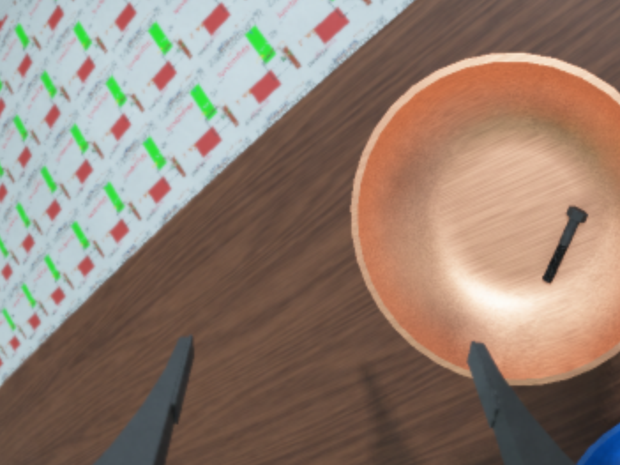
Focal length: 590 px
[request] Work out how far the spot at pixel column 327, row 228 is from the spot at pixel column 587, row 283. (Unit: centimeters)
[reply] around 12.5 cm
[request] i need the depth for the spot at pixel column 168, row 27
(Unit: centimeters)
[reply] around 129.1 cm
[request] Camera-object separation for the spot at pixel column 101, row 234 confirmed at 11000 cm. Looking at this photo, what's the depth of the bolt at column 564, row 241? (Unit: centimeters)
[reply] around 22.7 cm
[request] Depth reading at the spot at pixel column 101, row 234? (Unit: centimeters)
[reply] I think there's been a mix-up: it looks like 155.2 cm, not 11000 cm.
